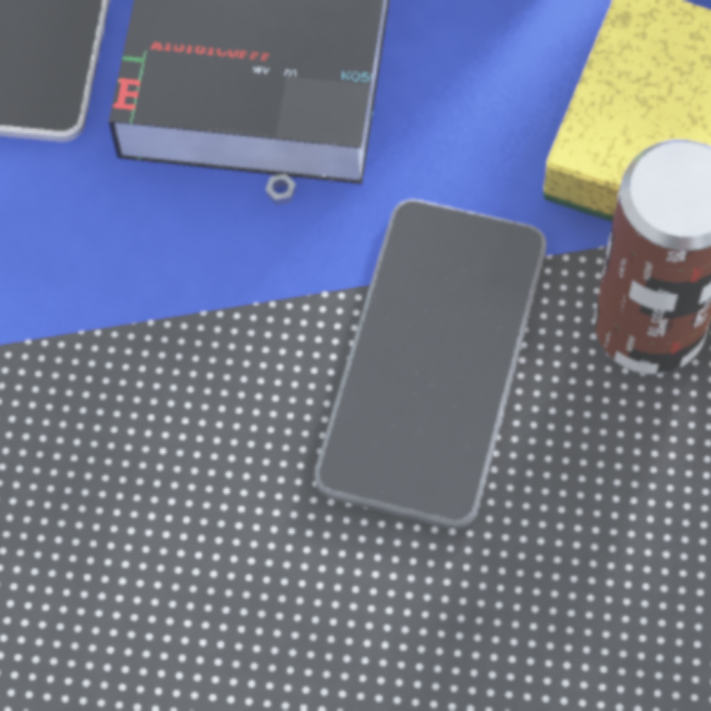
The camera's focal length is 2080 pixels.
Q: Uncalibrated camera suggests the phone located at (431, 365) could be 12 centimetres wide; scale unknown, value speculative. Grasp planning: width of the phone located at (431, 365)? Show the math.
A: Depth ≈ 97.8 cm
Endpoints: (355, 342), (509, 382)
Apparent size = √((509 - 355)² + (382 - 342)²) = 159 px
Actual size = depth × apparent size / focal length = 97.8 × 159 / 2080 = 7.5 cm
